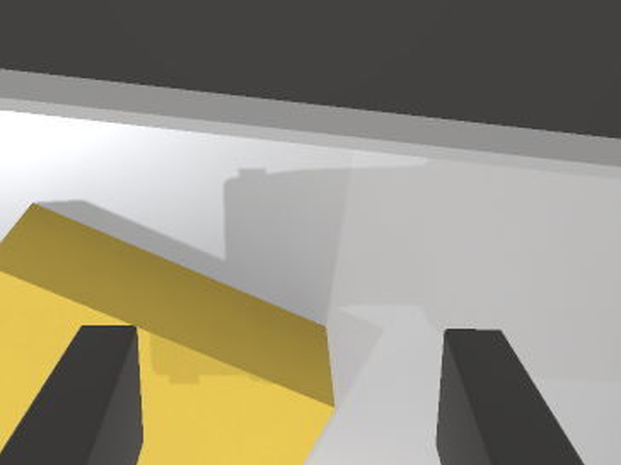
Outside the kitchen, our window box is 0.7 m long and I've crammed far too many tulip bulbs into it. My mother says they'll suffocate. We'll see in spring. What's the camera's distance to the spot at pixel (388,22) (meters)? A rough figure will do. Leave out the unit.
0.95
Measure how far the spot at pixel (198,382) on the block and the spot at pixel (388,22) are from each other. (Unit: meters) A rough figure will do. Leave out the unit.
0.84
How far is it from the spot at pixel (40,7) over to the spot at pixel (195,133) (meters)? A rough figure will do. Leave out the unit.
0.83
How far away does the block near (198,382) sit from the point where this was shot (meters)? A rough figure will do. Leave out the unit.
0.15
